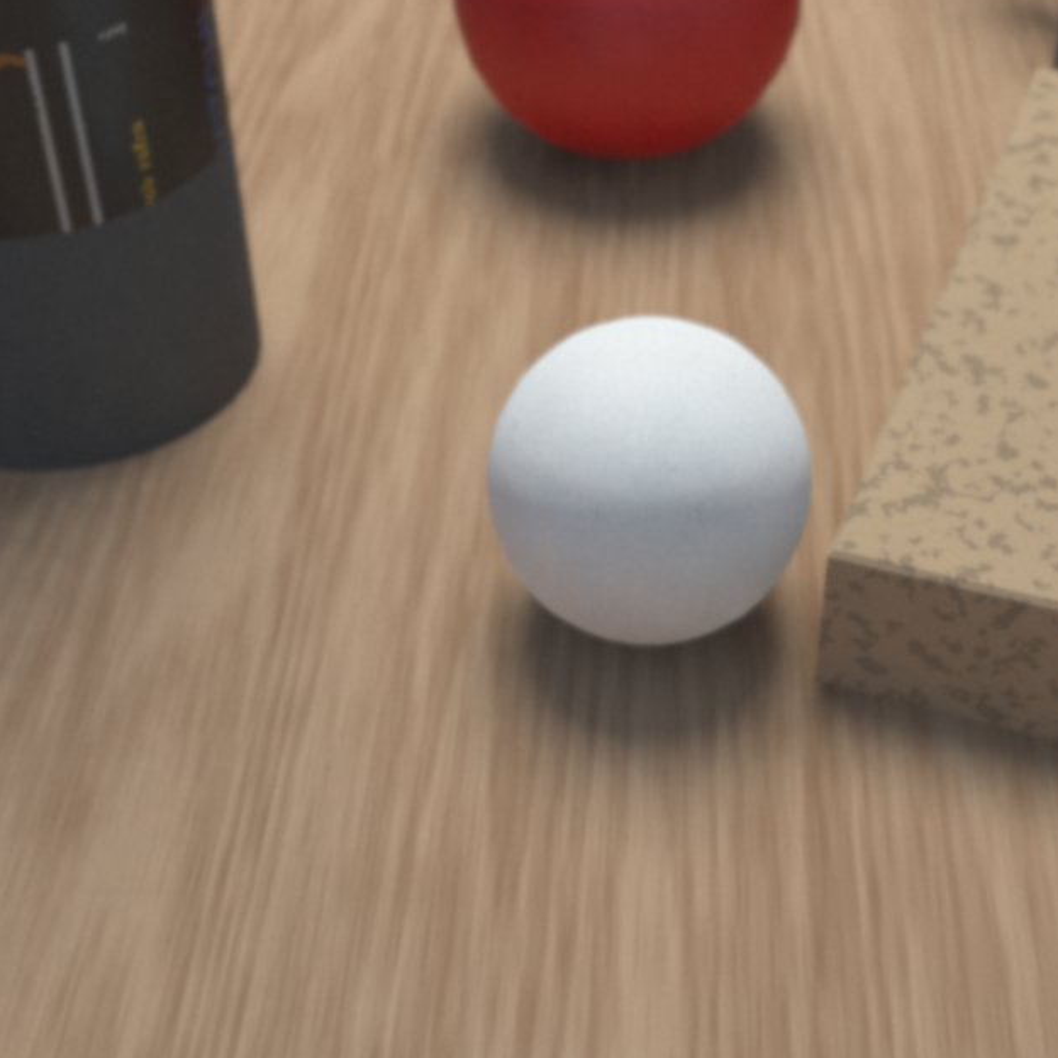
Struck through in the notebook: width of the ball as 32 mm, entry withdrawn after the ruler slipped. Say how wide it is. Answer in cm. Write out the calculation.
Distance from the camera ~ 25.3 cm
Edges: (506, 409), (794, 553)
Span in the image = sqrt((794 - 506)**2 + (553 - 409)**2) = 322 px
Focal length ~ 1990 px
Actual span = distance from the camera * span in the image / focal length = 25.3 * 322 / 1990 = 4.1 cm
